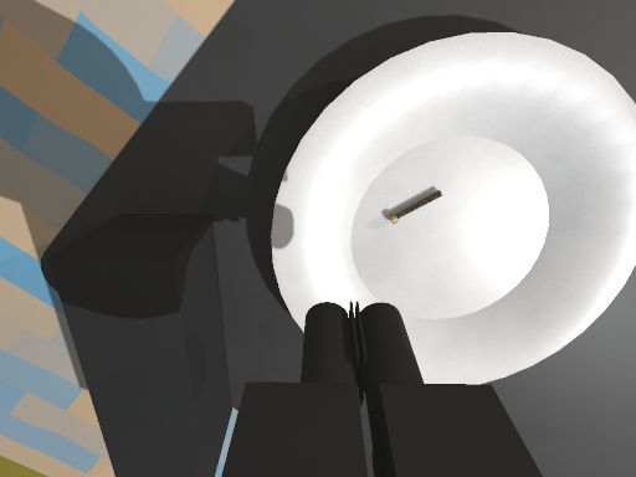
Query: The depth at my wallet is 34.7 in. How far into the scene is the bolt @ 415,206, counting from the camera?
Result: About 5.8 in
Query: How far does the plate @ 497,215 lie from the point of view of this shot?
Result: About 6 in
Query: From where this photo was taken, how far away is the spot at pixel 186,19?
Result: About 5 in
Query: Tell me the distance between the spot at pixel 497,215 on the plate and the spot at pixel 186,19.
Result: About 5.8 in
